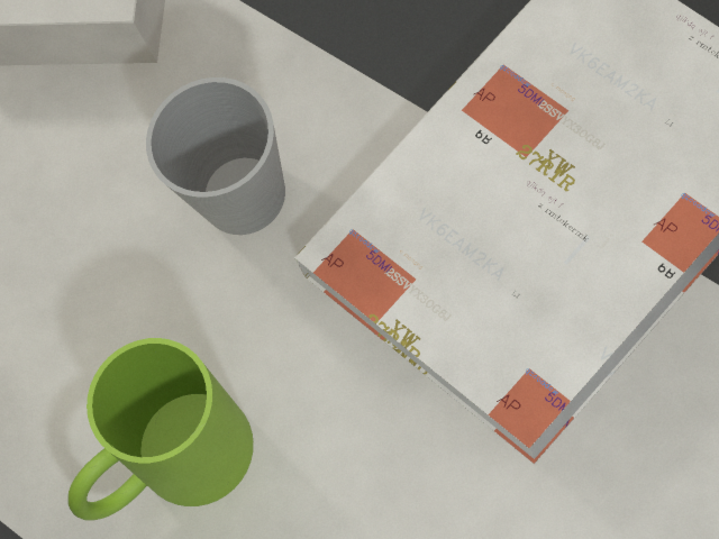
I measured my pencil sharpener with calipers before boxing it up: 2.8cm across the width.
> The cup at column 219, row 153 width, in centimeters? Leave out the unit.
9.2
